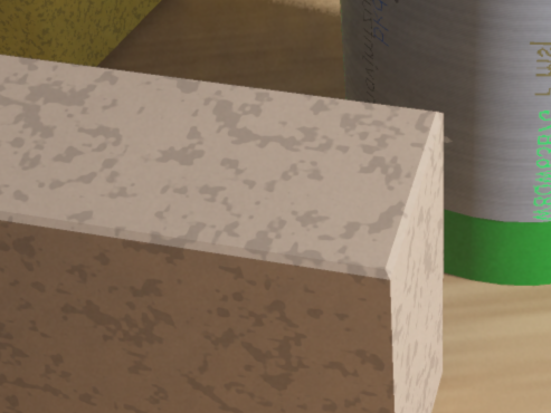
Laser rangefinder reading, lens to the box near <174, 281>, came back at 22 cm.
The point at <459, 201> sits 27.9 cm from the camera.
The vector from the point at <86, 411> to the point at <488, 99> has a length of 8.9 cm.
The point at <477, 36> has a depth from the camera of 25.1 cm.
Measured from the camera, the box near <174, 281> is 22 cm away.
